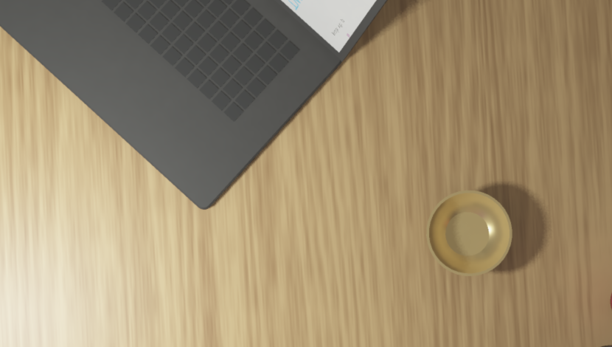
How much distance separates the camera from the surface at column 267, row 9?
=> Maybe 218 centimetres.
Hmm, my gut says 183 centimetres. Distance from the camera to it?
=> The camera is 218 centimetres from the surface at column 267, row 9.
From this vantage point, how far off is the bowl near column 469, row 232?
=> The bowl near column 469, row 232 sits about 217 centimetres away.
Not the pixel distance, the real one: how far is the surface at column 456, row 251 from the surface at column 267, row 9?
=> Roughly 35 centimetres.
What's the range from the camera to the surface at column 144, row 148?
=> Roughly 217 centimetres from the viewpoint.
